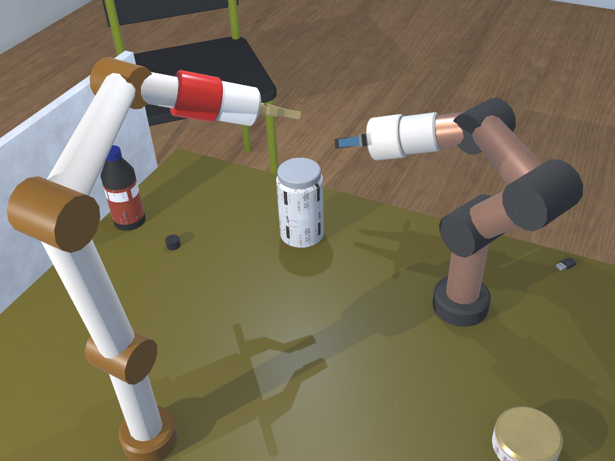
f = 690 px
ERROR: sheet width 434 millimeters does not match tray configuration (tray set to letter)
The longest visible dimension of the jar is 158 millimeters.
